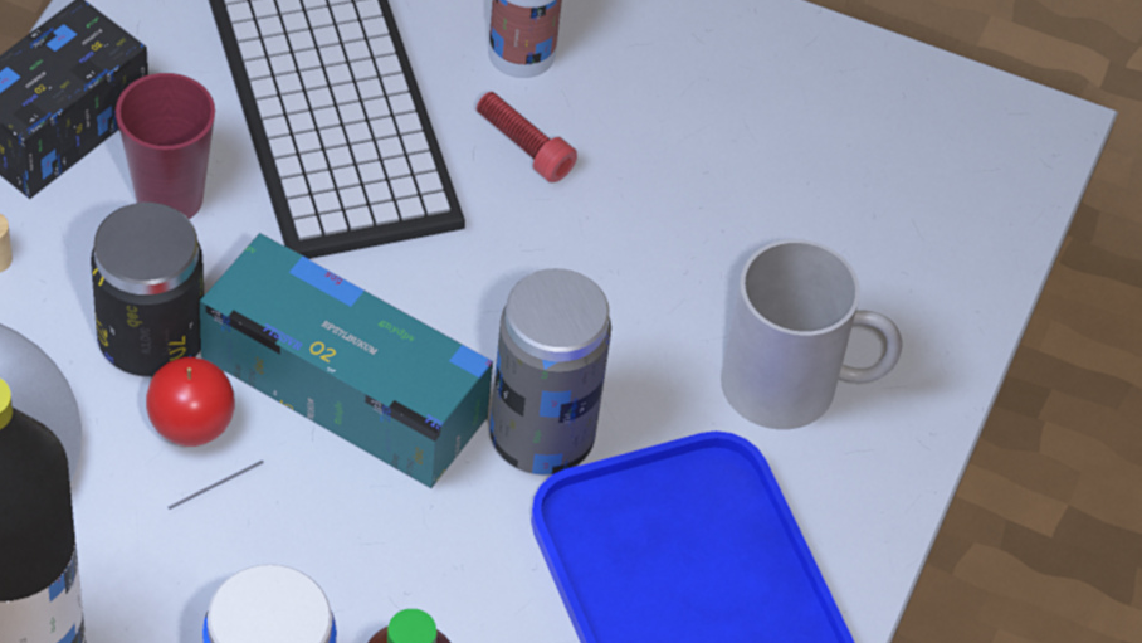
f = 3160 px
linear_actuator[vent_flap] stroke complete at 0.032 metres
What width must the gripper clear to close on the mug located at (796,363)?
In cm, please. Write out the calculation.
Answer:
Distance: about 216.0 cm
Edges: (721, 377), (859, 288)
Apparent size = sqrt((859 - 721)^2 + (377 - 288)^2) = 164 px
Real size = distance * apparent size / focal length = 216.0 * 164 / 3160 = 11.2 cm
